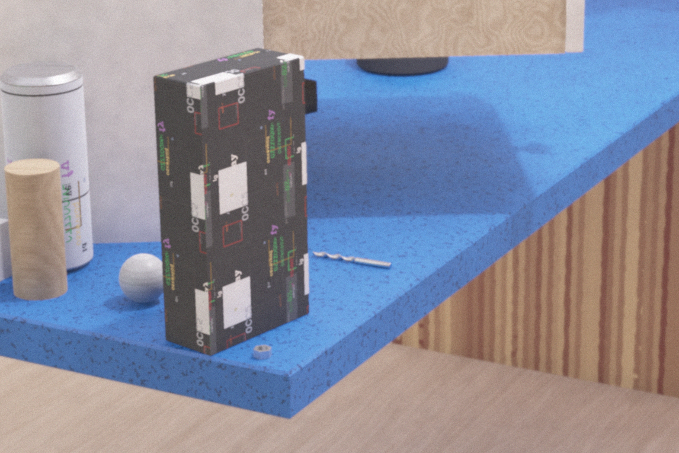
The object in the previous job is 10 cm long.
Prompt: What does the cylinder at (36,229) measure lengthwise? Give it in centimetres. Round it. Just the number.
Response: 9

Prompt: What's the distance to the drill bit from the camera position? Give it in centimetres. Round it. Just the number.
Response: 123

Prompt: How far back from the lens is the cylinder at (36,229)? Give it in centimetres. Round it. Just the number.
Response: 116

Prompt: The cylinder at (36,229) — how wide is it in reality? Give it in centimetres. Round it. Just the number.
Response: 3

